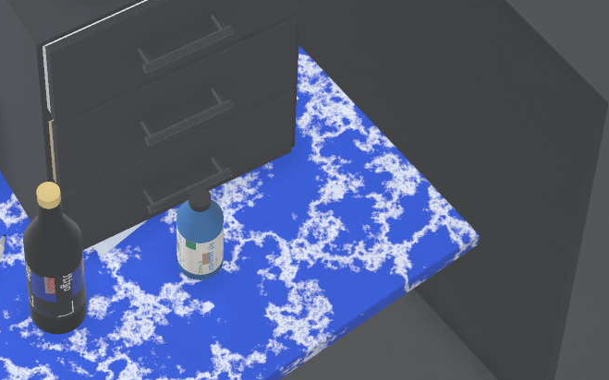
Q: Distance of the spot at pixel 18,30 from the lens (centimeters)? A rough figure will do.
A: approximately 381 centimeters
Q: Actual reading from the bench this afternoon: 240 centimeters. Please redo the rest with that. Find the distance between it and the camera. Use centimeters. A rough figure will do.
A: 240 centimeters
